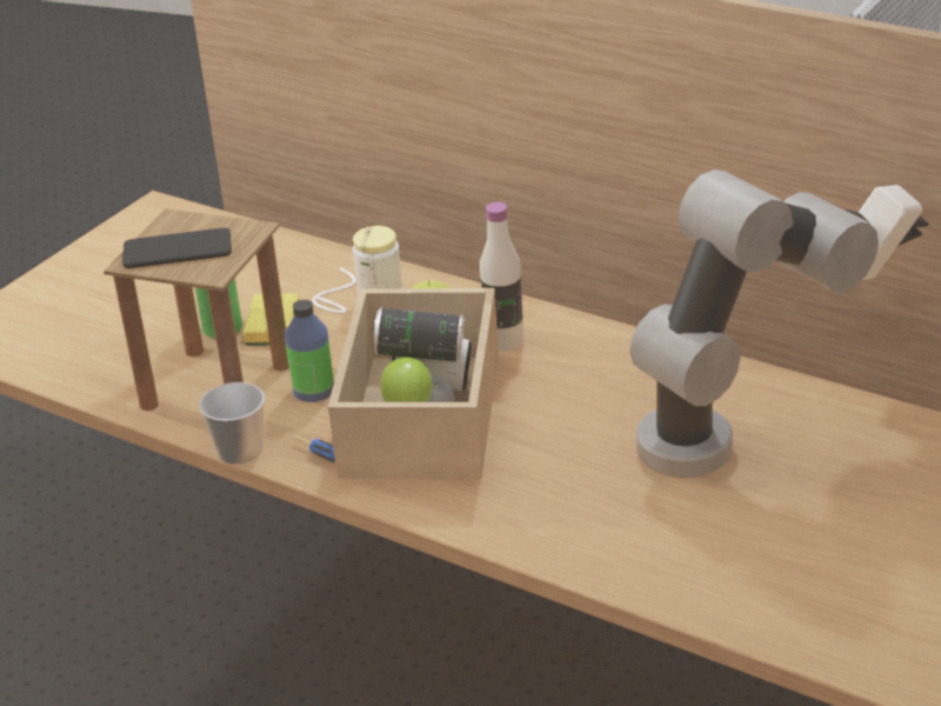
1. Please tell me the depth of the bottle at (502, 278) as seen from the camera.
About 261 centimetres from the camera.
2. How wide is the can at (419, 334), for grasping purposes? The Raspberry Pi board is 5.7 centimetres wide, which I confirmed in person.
I'd put it at 6 centimetres.
